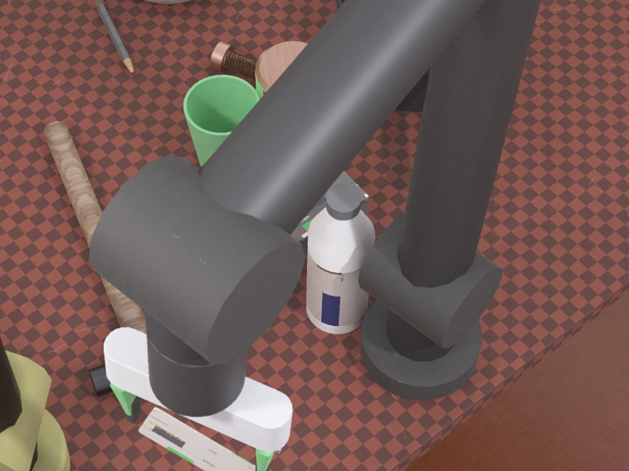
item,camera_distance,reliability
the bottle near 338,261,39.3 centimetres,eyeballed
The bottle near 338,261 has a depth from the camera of 129.4 centimetres.
